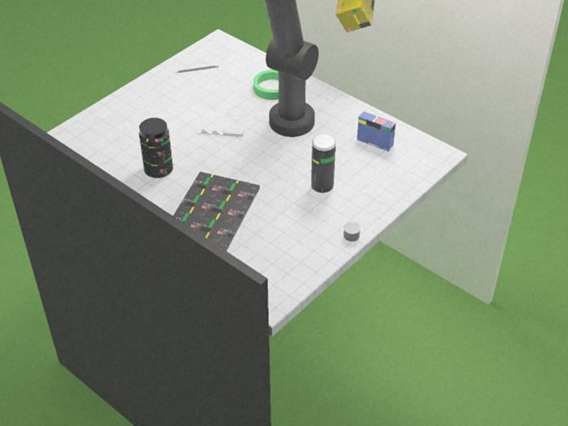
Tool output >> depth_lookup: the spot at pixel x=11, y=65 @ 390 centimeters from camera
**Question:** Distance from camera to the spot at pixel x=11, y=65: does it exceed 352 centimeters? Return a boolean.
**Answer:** true

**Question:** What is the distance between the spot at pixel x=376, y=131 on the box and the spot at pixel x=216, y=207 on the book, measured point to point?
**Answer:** roughly 43 centimeters

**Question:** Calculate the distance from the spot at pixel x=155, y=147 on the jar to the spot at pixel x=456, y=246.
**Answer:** roughly 119 centimeters

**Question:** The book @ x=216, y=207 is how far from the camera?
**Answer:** roughly 207 centimeters

